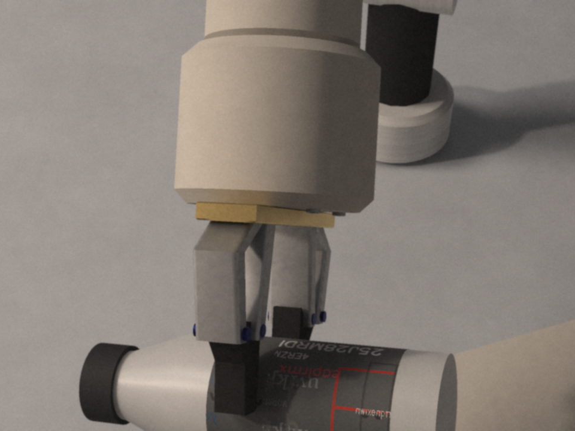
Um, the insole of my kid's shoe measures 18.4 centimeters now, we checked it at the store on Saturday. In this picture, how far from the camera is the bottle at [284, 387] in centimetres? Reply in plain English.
The distance from the camera to the bottle at [284, 387] is 35.1 centimeters.

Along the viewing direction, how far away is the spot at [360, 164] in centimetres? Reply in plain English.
Along the camera's viewing axis, the spot at [360, 164] is 35.5 centimeters out.

